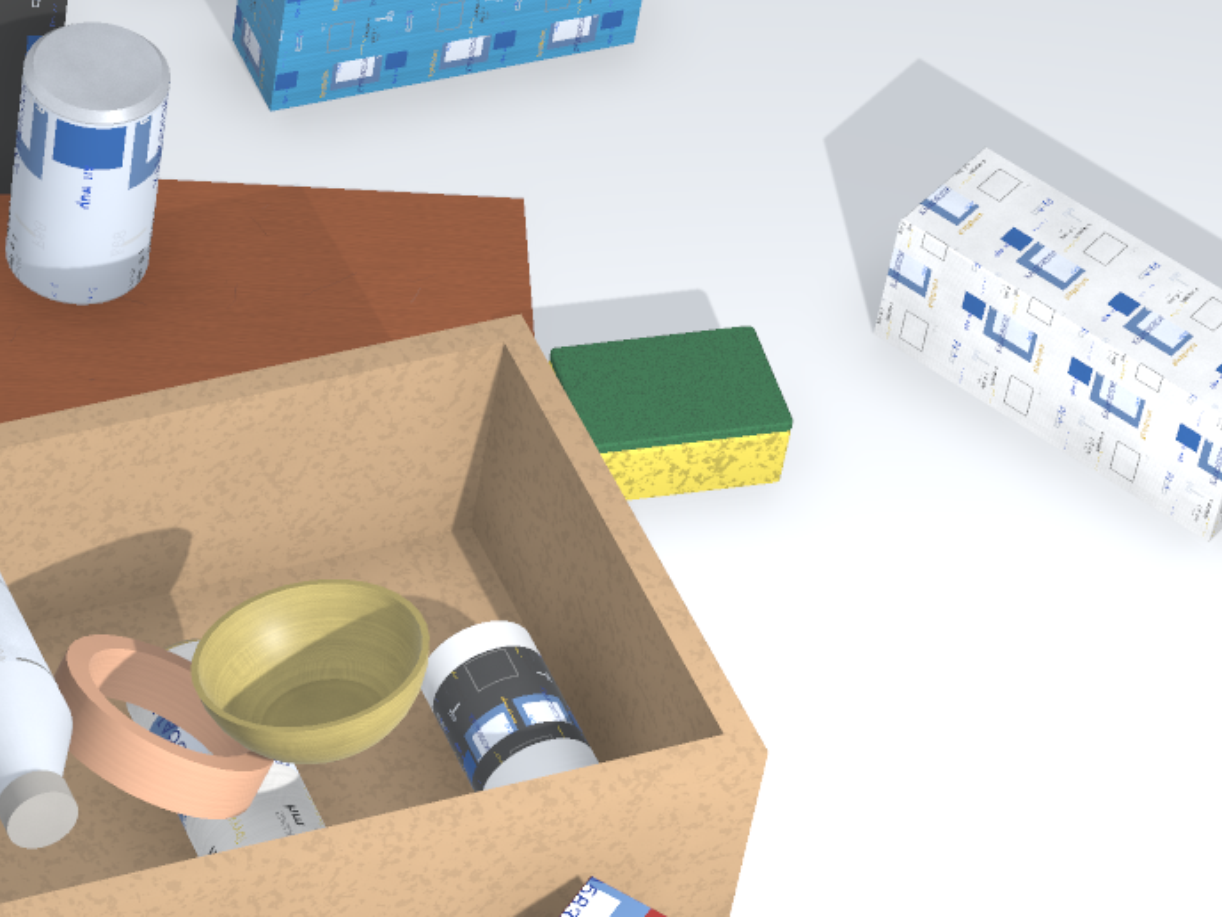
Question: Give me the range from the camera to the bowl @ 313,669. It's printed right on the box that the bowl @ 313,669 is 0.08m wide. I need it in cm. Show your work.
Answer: Actual size = 8.0 cm (given)
Opposite edges: (190, 671), (425, 671)
Size in the image = 425 - 190 = 235 px
Focal length ≈ 6410 px
Depth = focal length * actual size / size in the image = 6410 * 8.0 / 235 = 218.2 cm
